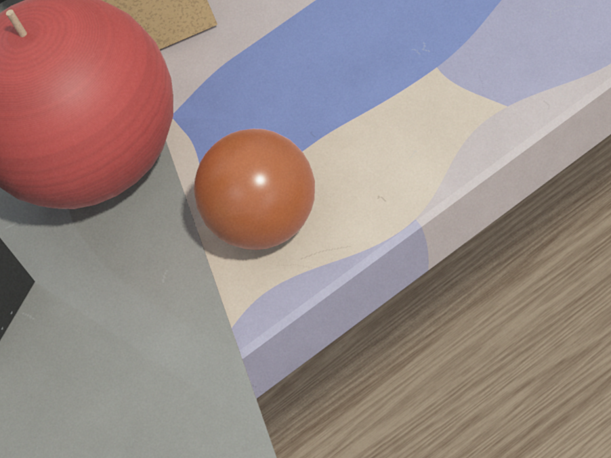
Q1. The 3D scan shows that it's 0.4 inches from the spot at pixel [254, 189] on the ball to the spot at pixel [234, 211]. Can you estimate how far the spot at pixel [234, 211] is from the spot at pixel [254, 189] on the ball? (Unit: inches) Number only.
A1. 0.4

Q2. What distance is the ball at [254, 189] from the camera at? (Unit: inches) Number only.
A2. 16.1

